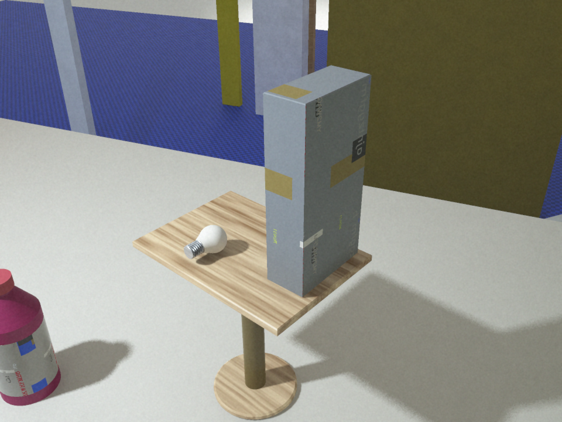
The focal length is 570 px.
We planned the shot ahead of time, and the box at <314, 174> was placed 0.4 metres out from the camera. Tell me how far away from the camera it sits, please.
0.4 metres
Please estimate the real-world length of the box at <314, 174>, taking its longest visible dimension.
about 0.173 metres
